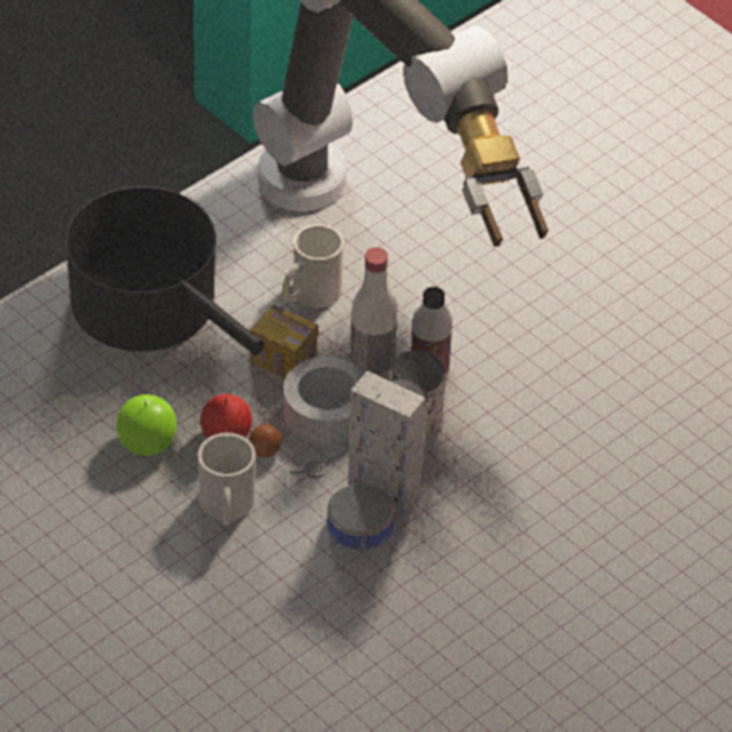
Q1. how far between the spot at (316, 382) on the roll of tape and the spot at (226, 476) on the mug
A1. Straight-line distance, the spot at (316, 382) on the roll of tape to the spot at (226, 476) on the mug: 0.8 ft.

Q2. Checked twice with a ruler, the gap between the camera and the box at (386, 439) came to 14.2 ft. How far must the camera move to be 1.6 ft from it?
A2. It works out to 12.6 ft.

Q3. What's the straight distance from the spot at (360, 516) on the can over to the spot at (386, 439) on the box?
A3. Going straight from the spot at (360, 516) on the can to the spot at (386, 439) on the box covers 0.3 ft.

